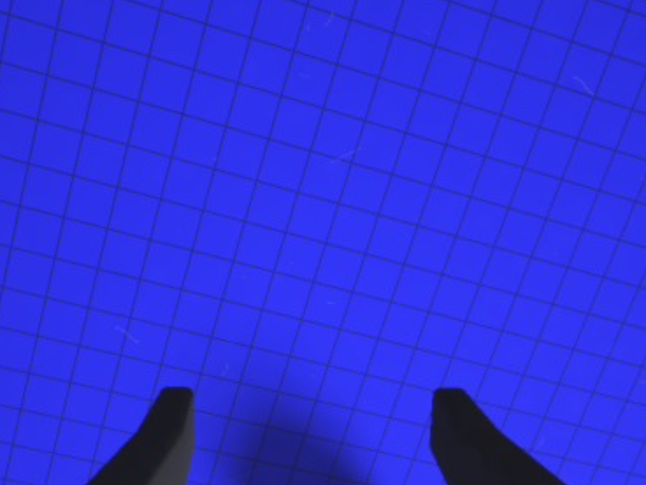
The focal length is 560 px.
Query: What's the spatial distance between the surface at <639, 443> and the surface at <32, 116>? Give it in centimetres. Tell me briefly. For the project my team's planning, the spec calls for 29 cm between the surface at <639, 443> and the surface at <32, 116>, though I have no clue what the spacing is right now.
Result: 39 cm or so.
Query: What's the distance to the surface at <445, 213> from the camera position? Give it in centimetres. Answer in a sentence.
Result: It's about 30 cm away.
